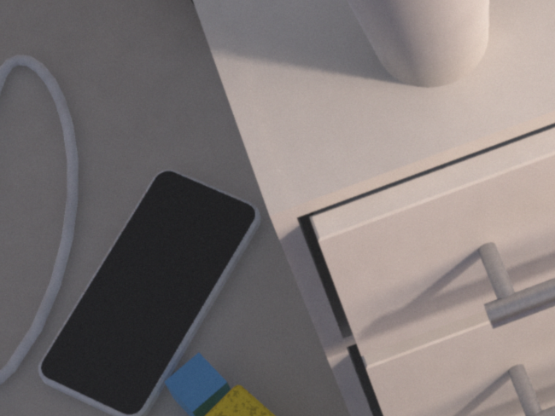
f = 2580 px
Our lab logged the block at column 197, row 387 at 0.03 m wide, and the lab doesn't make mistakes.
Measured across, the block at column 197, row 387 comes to 0.03 m.
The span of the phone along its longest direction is 0.16 m.
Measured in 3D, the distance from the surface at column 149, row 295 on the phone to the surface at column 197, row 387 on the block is 0.08 m.
